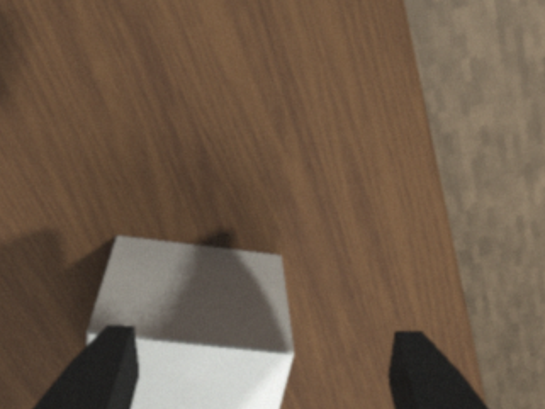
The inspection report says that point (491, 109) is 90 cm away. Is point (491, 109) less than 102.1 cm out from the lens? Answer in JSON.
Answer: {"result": true}
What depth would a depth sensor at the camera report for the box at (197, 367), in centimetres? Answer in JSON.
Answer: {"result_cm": 17.9}
